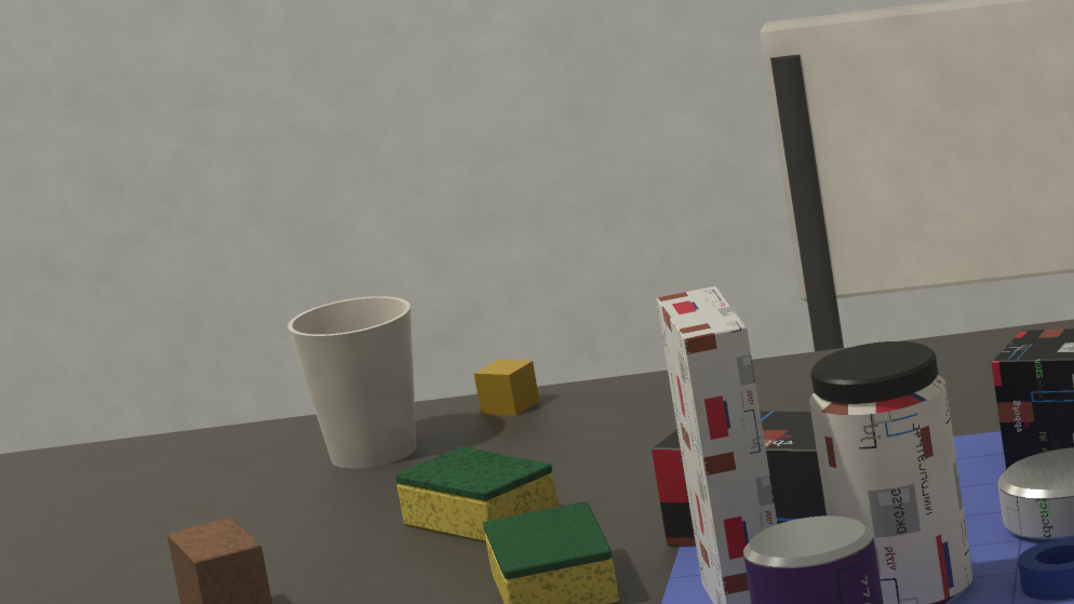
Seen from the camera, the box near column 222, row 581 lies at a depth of 3.08 meters.
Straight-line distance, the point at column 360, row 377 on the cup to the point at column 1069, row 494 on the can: 0.58 meters.
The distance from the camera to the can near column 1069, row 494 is 3.02 meters.
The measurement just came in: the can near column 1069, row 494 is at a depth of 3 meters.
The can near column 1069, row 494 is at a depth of 3 meters.
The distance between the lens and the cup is 3.34 meters.
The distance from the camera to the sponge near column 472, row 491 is 3.17 meters.
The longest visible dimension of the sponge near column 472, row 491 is 0.11 meters.
